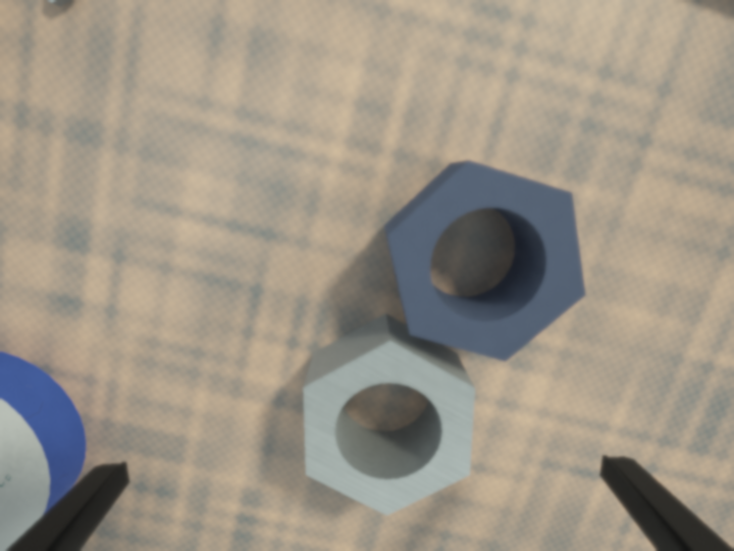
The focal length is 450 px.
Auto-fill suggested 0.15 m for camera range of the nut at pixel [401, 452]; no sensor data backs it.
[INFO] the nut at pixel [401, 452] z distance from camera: 0.114 m
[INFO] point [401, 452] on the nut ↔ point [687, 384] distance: 0.081 m
